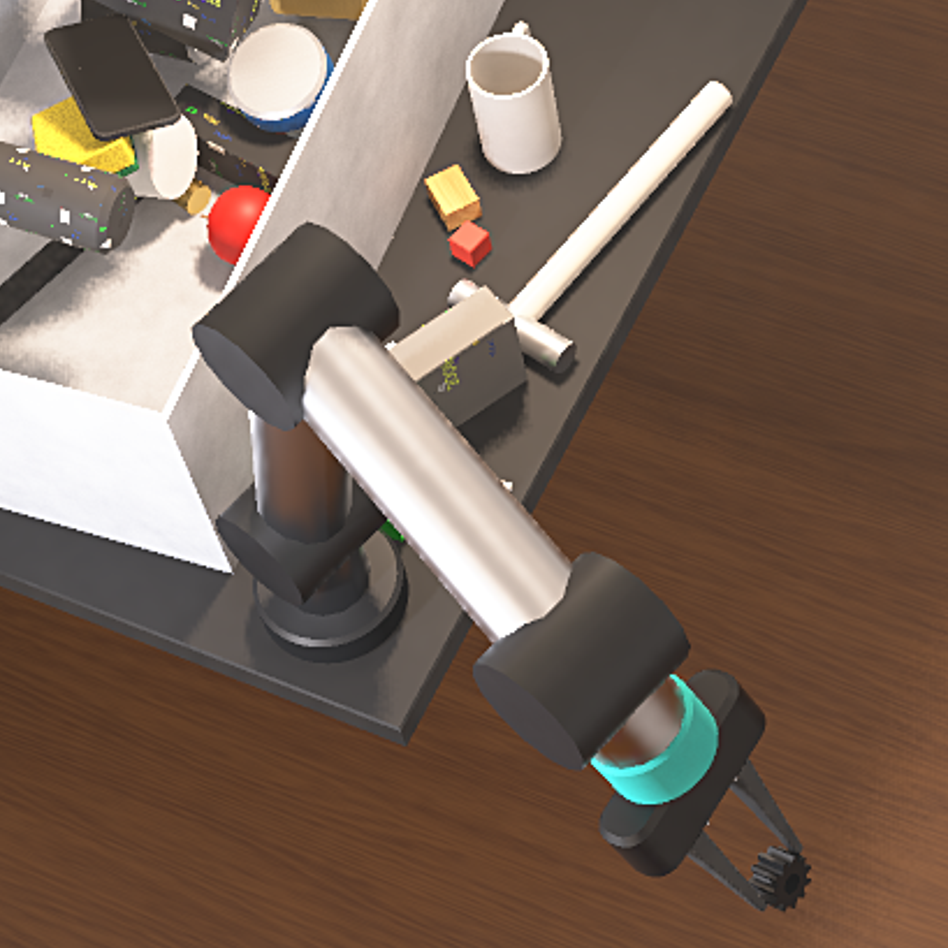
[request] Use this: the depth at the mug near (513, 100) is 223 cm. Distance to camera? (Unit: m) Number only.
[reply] 2.23
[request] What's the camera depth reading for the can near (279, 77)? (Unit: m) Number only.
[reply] 2.28
